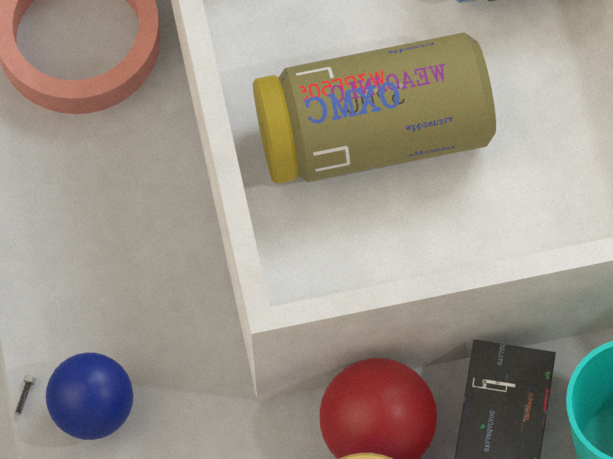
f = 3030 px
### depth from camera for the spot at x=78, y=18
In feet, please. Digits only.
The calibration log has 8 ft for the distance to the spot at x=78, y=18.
8

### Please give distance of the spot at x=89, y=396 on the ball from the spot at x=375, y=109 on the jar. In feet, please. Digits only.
1

